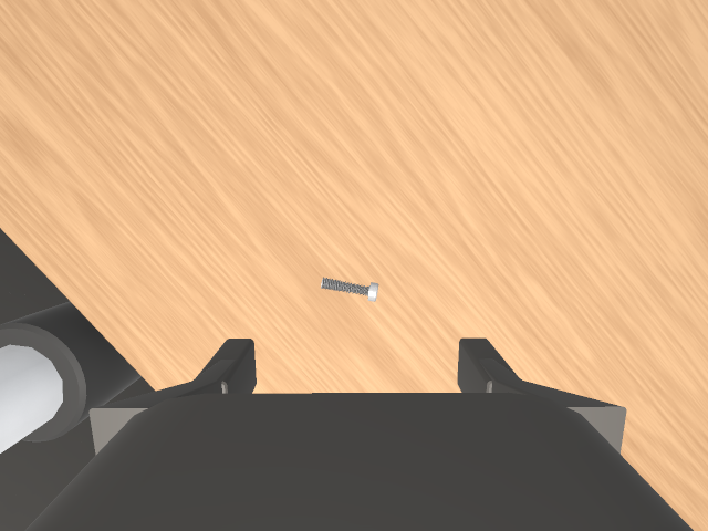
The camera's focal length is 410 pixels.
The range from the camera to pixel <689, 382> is 0.27 metres.
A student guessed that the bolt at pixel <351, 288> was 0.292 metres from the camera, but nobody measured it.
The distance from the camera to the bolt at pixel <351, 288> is 0.267 metres.
